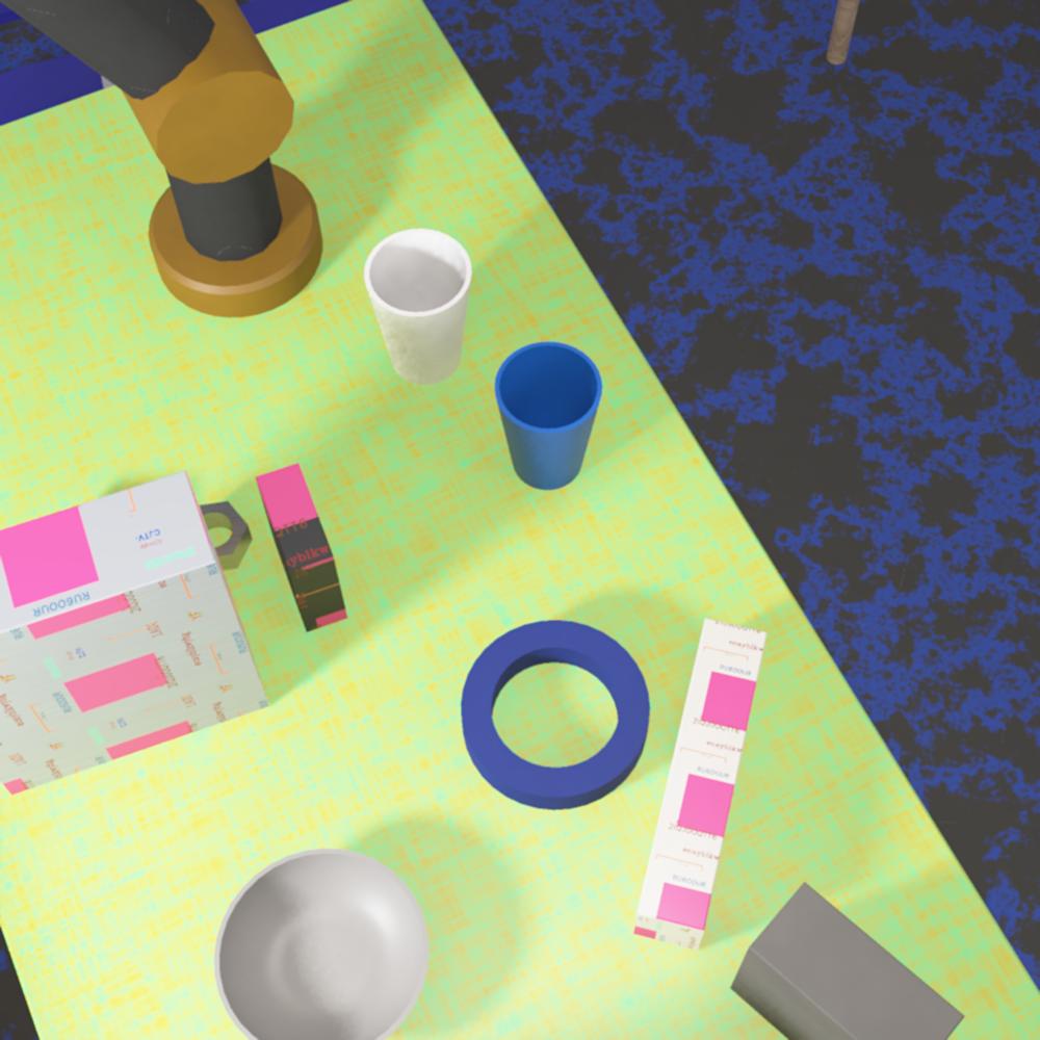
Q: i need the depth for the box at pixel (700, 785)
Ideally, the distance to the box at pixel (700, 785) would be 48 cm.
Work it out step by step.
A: Real span ≈ 3.7 cm
Edges: (668, 776), (732, 791)
Apparent span = √((732 - 668)² + (791 - 776)²) = 66 px
Focal length ≈ 1690 px
Distance from the camera = focal length × real span / apparent span = 1690 × 3.7 / 66 = 94.7 cm
